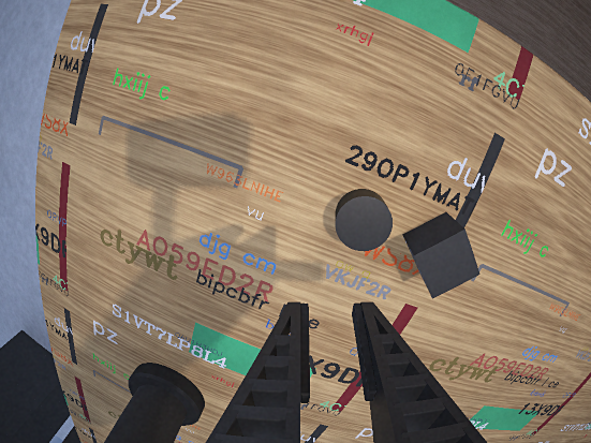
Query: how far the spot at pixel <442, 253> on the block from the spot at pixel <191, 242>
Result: 17.8 cm
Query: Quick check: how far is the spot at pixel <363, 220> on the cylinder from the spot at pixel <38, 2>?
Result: 200.6 cm
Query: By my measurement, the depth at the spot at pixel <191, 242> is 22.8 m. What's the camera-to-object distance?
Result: 22.8 m can't be right. It looks like about 22.8 cm.
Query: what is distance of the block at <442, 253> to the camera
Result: 17 cm
